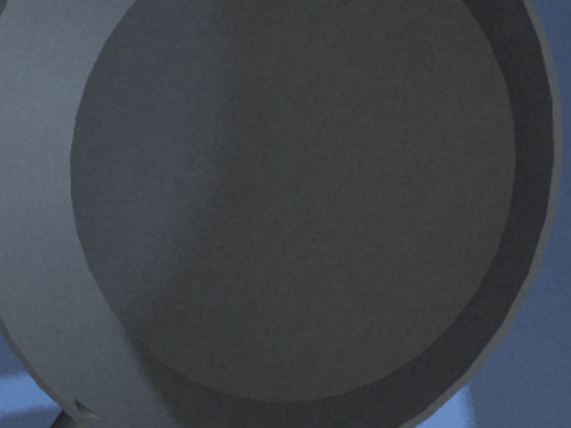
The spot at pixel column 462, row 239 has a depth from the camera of 654 millimeters.
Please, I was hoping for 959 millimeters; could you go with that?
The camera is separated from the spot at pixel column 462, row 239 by 654 millimeters.
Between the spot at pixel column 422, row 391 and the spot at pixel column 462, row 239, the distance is 62 millimeters.
